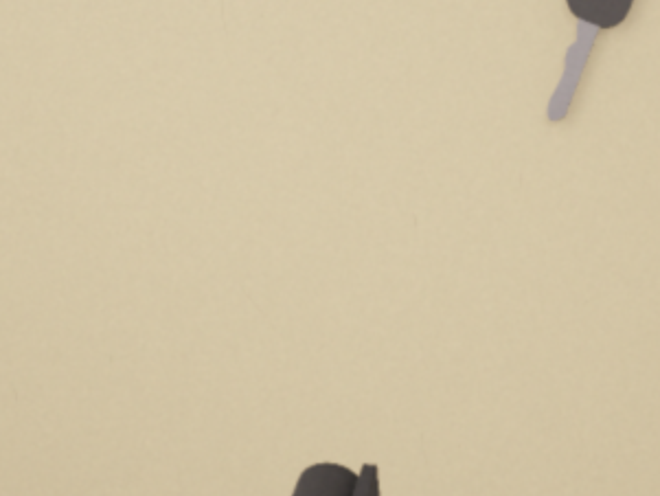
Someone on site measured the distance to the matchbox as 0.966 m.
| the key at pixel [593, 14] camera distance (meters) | 0.303 |
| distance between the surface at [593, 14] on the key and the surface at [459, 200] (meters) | 0.076 |
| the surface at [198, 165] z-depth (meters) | 0.352 |
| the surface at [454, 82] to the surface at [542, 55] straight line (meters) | 0.031 |
